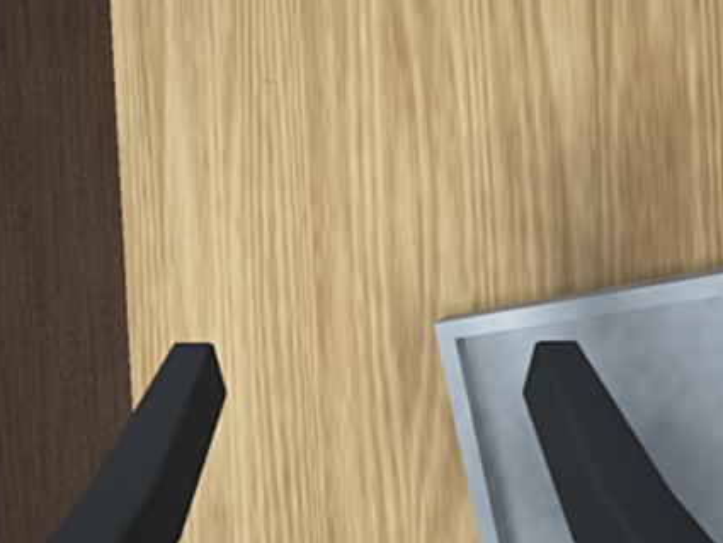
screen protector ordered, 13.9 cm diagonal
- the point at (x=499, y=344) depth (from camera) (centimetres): 21.3
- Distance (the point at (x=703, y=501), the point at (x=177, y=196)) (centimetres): 29.2
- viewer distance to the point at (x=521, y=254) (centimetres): 21.2
